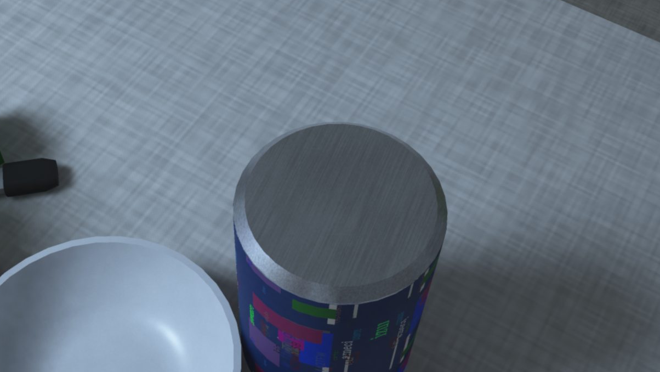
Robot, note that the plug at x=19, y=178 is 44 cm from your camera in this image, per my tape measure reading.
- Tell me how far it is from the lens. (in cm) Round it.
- 44 cm
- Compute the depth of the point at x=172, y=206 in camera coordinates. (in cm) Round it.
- ~45 cm
